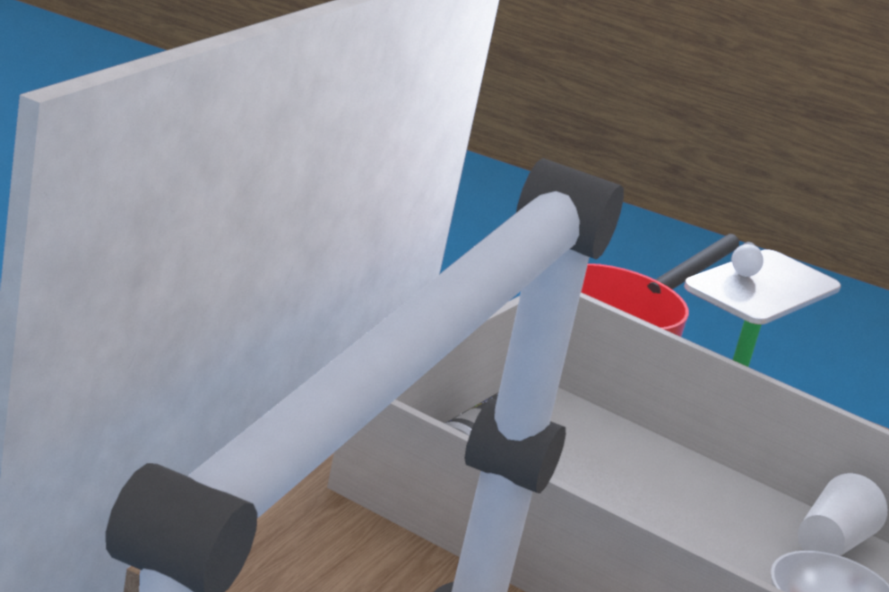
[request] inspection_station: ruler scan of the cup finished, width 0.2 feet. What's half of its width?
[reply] 0.1 feet
